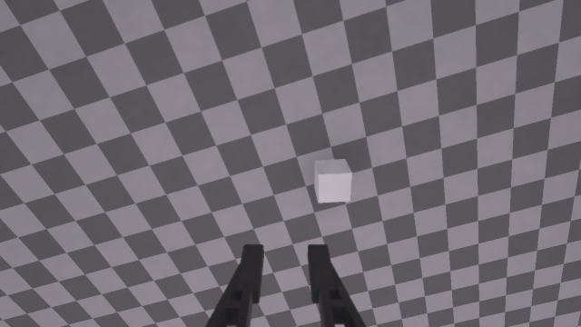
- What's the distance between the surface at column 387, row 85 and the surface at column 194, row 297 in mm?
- ~221 mm
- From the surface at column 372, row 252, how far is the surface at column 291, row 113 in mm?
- ~131 mm
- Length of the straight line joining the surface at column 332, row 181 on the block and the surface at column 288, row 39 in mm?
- ~85 mm
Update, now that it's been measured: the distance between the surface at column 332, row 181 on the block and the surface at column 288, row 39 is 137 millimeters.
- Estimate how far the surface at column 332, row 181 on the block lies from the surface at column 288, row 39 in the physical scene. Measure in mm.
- 137 mm
